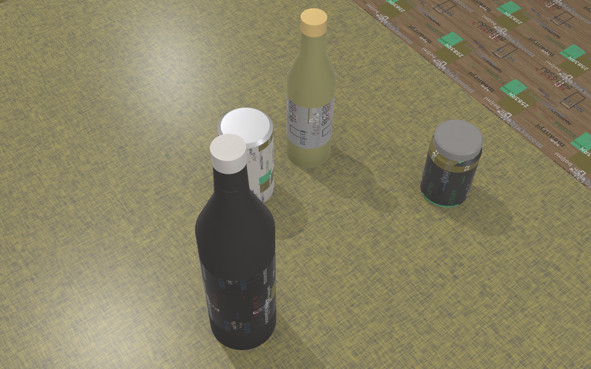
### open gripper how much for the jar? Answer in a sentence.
The true width of the jar is 6.1 centimetres.

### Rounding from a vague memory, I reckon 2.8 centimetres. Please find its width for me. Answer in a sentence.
For the jar, the width is 6.1 centimetres.

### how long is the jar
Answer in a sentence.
The longest visible dimension of the jar is 11.5 centimetres.

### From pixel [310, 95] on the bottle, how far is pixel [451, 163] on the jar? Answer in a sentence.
As the crow flies, pixel [310, 95] on the bottle to pixel [451, 163] on the jar is 18.8 centimetres.

